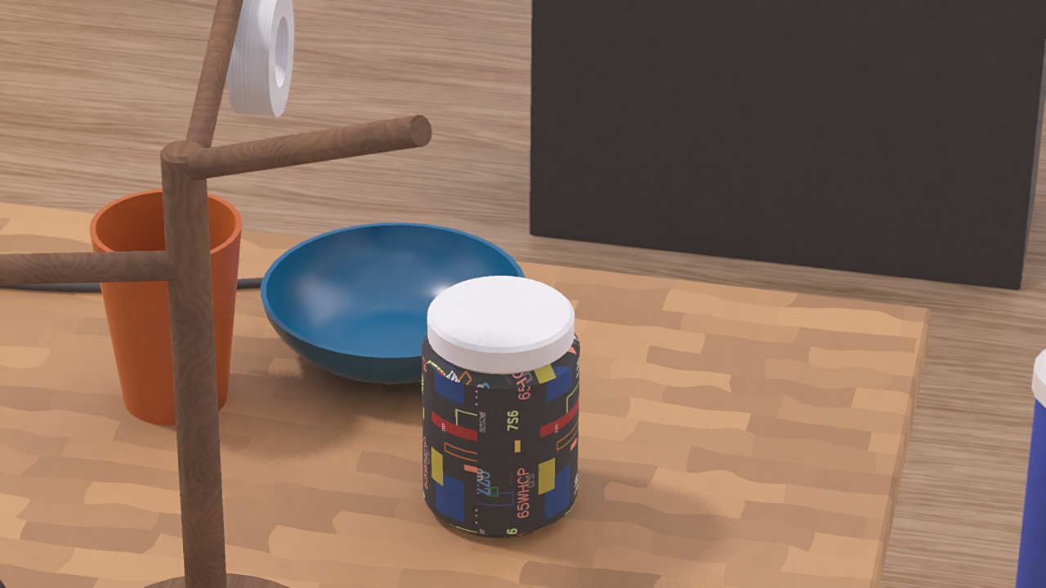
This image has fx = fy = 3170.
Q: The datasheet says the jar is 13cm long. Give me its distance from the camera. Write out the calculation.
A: Actual size ~ 13.0 cm (as stated)
Endpoints: (500, 276), (500, 537)
Size in the image = 537 - 276 = 261 px
Distance from the camera = focal length * actual size / size in the image = 3170 * 13.0 / 261 = 157.9 cm
